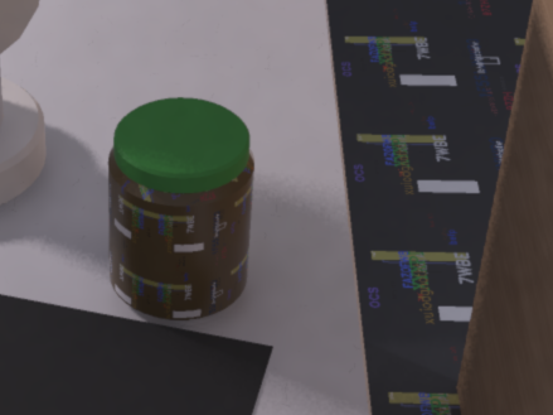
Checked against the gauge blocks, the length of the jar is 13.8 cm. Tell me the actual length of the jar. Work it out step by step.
Actual span: about 13.8 cm (as stated)
No estimate is needed, so the answer is 13.8 cm.
